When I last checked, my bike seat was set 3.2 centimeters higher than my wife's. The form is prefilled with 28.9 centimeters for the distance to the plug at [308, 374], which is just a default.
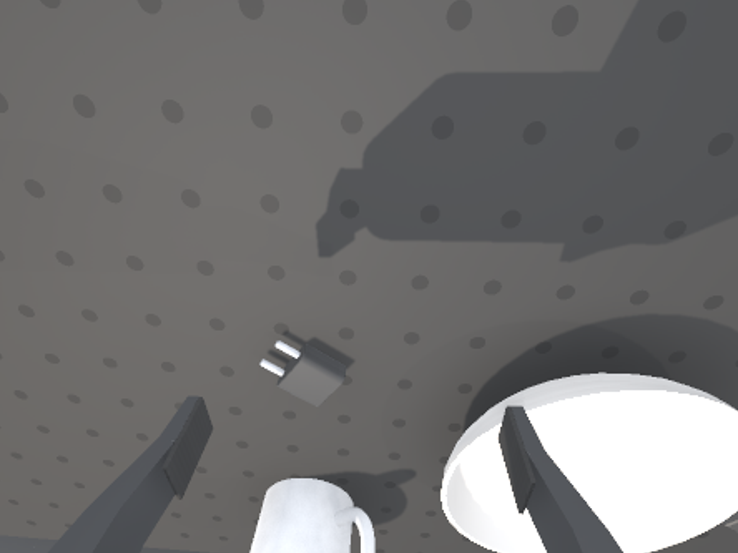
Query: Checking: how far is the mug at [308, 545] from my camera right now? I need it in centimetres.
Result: Measured from the camera, the mug at [308, 545] is 26.9 centimeters away.
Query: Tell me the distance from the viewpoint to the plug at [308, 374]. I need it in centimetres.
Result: The plug at [308, 374] sits 23 centimeters from the camera.
